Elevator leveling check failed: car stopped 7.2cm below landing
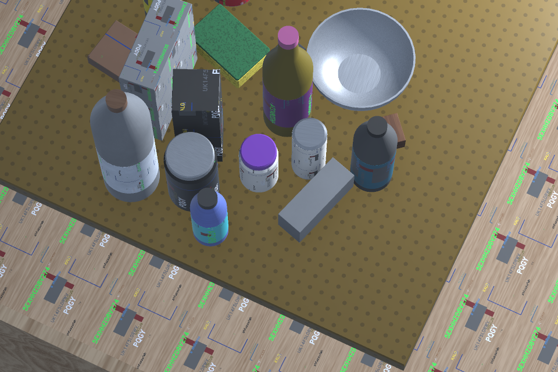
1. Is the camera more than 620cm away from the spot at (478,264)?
no
